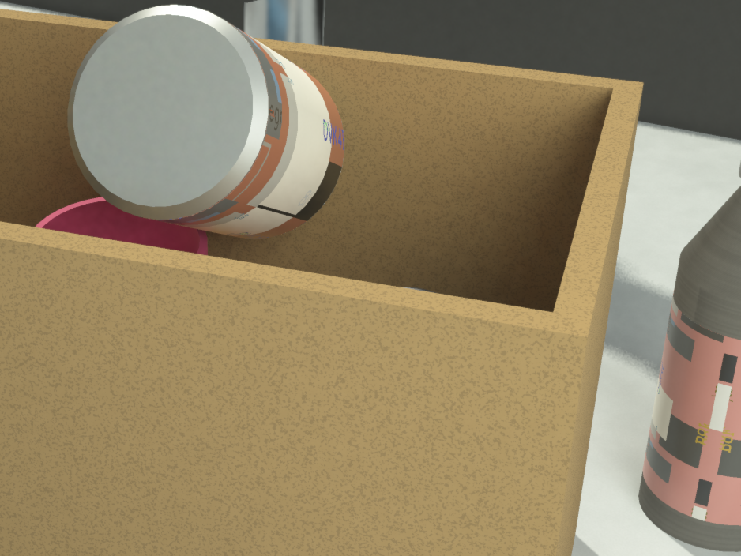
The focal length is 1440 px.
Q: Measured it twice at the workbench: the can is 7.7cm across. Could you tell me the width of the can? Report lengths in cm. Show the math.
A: True span = 7.7 cm (given)
So the width is 7.7 cm.
